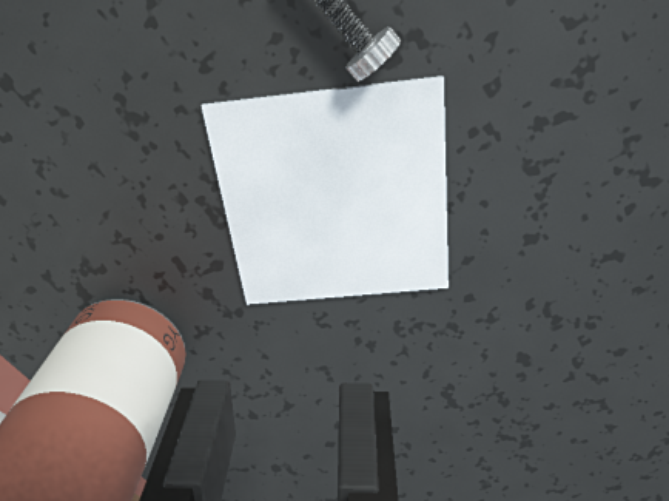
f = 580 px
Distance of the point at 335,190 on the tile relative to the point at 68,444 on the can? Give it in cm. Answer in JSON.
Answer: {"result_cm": 12.8}
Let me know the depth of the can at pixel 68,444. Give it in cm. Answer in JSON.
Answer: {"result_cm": 18.1}
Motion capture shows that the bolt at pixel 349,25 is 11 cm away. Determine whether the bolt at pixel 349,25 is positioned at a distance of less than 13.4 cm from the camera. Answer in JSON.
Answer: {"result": true}
